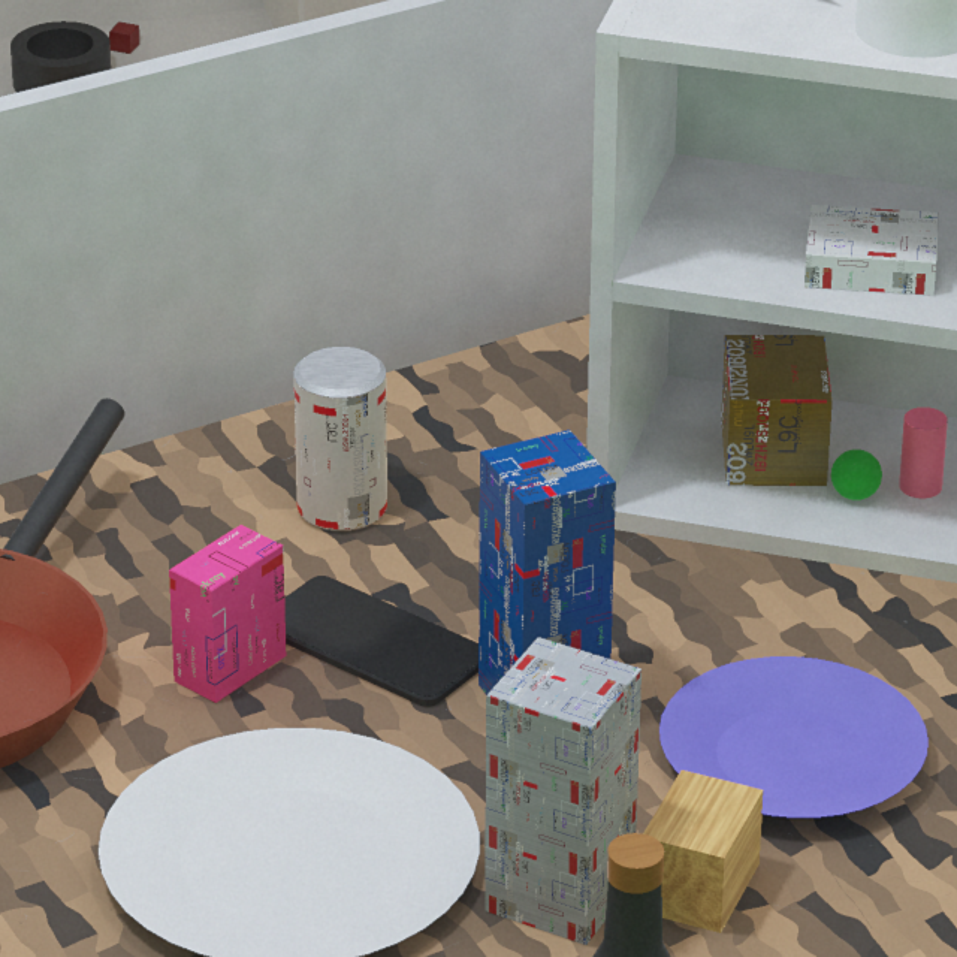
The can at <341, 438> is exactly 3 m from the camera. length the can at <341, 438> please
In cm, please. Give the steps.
Depth ≈ 300.0 cm (your figure)
Endpoints: (338, 347), (343, 531)
Apparent span = sqrt((343 - 338)^2 + (531 - 347)^2) = 184 px
Focal length ≈ 4080 px
Actual span = depth * apparent span / focal length = 300.0 * 184 / 4080 = 13.5 cm
